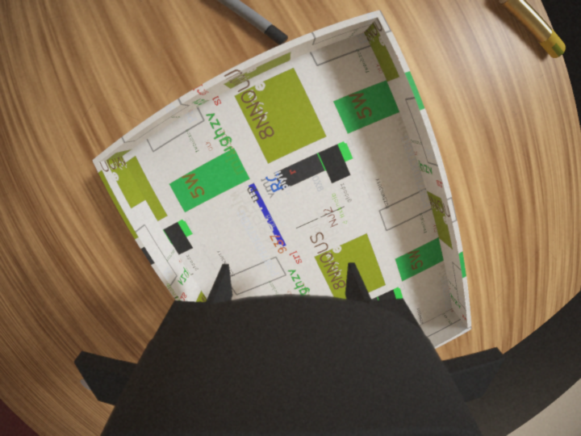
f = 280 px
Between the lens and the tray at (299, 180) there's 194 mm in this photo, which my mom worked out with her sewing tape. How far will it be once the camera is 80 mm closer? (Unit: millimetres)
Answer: 114 mm
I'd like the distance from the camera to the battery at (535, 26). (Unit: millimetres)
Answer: 136 mm
